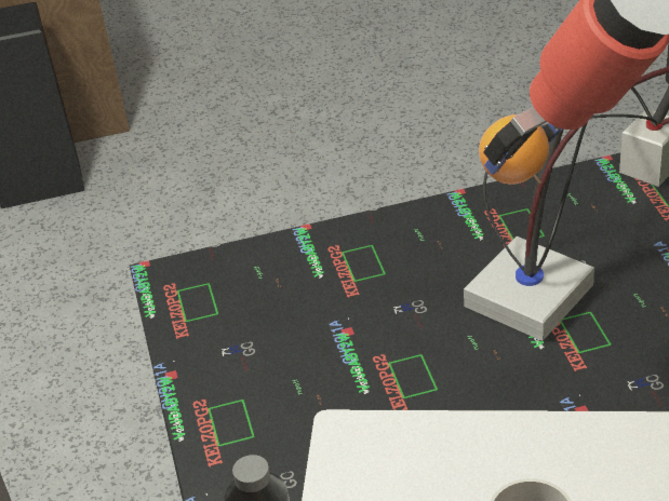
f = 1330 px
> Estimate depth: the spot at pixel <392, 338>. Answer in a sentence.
The depth is 139 cm.
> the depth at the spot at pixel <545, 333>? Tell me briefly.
Maybe 136 cm.
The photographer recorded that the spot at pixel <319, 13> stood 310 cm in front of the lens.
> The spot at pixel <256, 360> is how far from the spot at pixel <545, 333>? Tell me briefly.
Straight line: 30 cm.
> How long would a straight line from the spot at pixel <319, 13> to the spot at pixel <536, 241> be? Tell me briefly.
Straight line: 183 cm.
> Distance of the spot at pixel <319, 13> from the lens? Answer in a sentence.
That's 310 cm.
